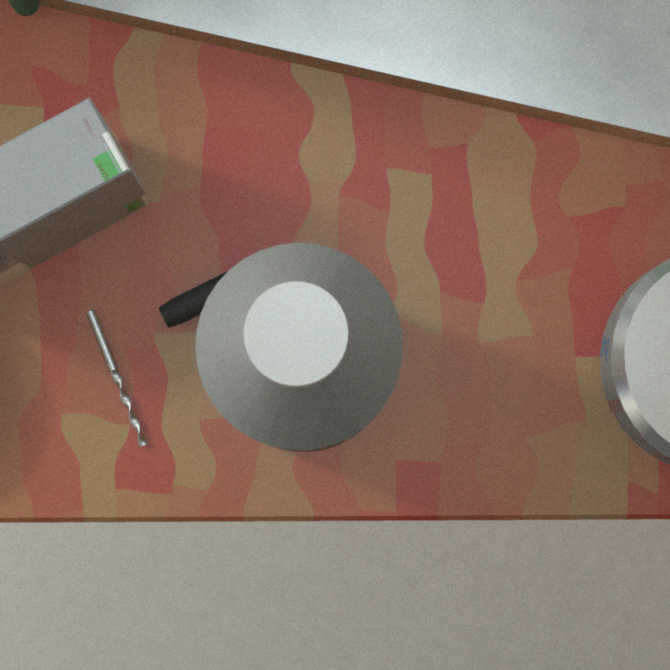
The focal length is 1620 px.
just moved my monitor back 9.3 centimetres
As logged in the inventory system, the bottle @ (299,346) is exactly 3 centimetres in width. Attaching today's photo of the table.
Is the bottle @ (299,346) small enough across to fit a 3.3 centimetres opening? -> Yep.
